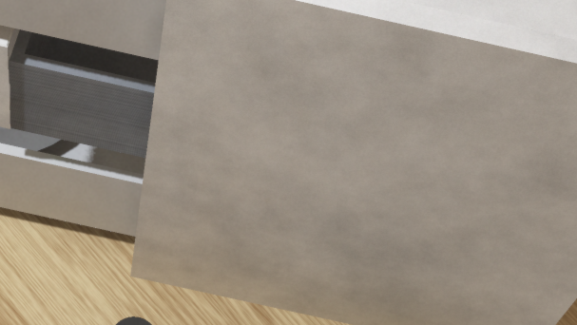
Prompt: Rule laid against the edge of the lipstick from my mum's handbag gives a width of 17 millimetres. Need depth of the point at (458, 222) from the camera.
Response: 863 millimetres

